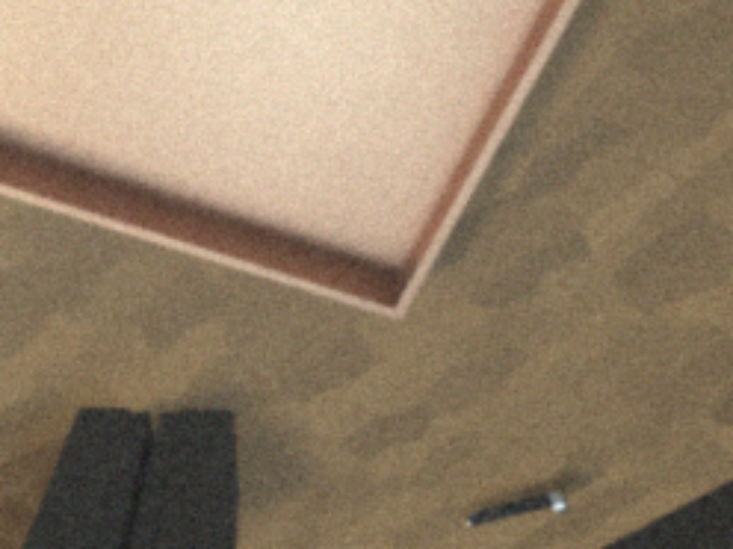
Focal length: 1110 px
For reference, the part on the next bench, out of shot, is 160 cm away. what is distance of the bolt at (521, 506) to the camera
approx. 28.9 cm
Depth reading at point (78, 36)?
approx. 20.8 cm
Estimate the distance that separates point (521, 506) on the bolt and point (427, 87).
approx. 12.6 cm
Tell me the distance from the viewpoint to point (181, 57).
approx. 21 cm
